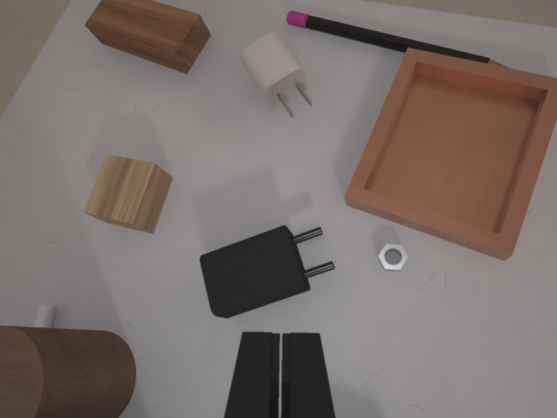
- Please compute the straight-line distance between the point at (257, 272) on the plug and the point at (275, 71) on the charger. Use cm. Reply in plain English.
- A string stretched from the point at (257, 272) on the plug to the point at (275, 71) on the charger would measure 11.4 cm.
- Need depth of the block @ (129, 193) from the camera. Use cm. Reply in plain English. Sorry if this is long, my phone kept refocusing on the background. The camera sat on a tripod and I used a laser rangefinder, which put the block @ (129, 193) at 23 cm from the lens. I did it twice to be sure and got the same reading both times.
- The z-distance from the camera to the block @ (129, 193) is 23 cm.
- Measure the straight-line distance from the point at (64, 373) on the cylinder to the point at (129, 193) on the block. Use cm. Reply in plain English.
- Straight-line distance, the point at (64, 373) on the cylinder to the point at (129, 193) on the block: 9.7 cm.
